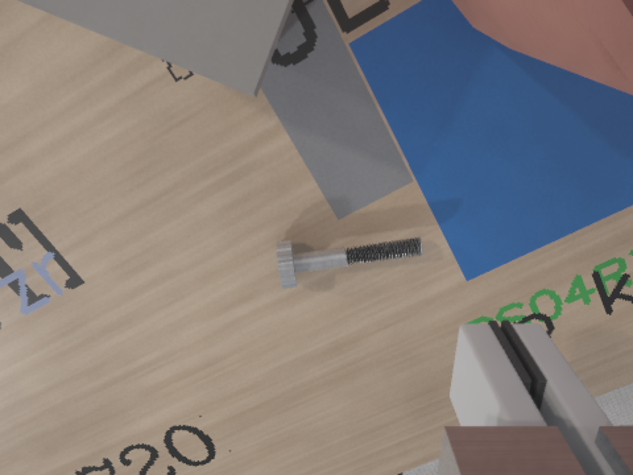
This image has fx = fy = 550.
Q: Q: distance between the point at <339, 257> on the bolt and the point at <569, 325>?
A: 0.086 m.
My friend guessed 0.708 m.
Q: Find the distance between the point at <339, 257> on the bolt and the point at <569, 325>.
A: 0.086 m.
